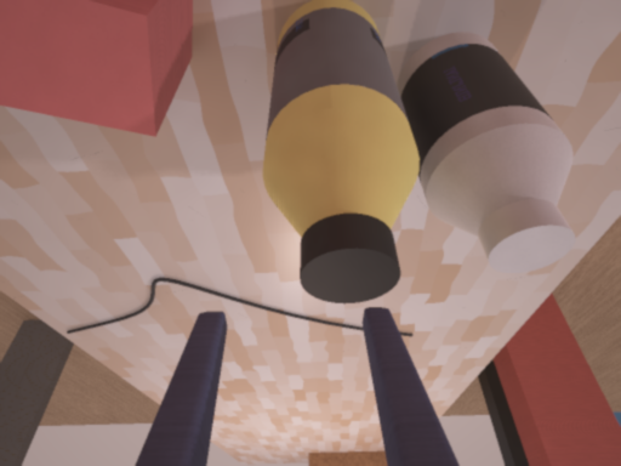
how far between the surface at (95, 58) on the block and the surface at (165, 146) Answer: About 12.3 cm, straight-line.
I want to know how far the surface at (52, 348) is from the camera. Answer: Roughly 205.3 cm from the viewpoint.
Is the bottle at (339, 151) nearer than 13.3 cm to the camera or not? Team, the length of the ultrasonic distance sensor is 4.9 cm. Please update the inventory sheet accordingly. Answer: yes
